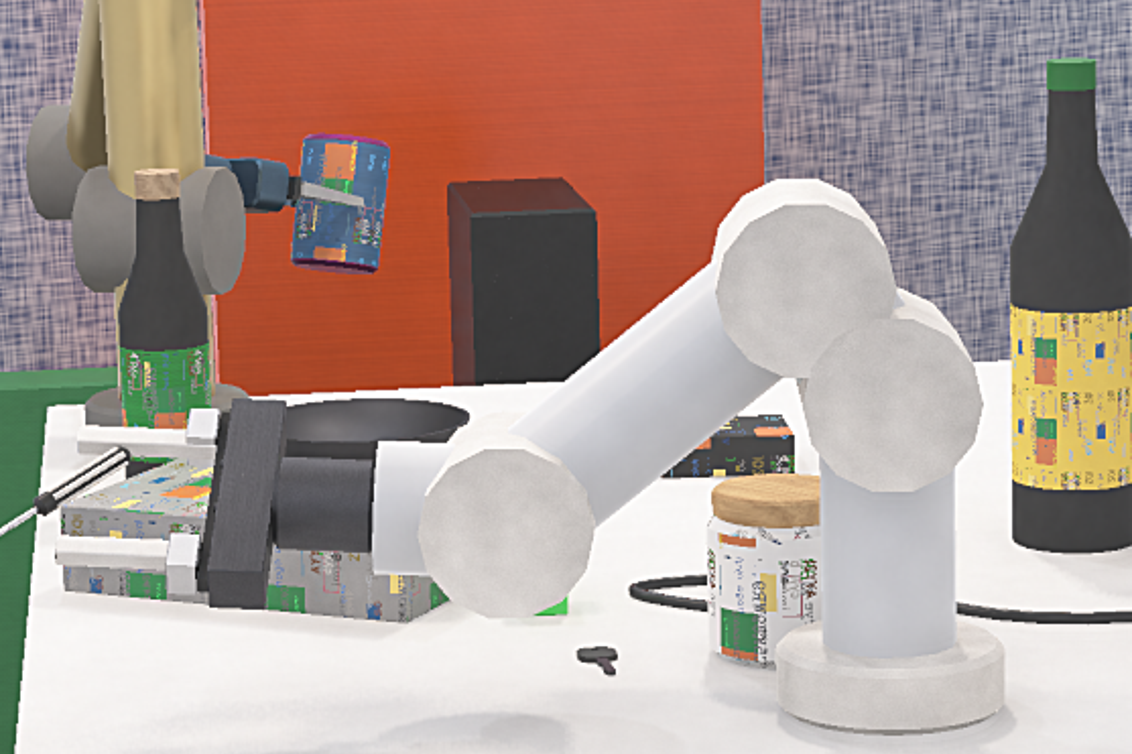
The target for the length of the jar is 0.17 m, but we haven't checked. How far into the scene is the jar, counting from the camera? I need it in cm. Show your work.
Physical size ≈ 10.9 cm
Edge pixels: (764, 474), (764, 667)
Size in the image = 667 - 474 = 193 px
Focal length ≈ 3570 px
Distance = focal length · physical size / size in the image = 3570 · 10.9 / 193 = 201.6 cm
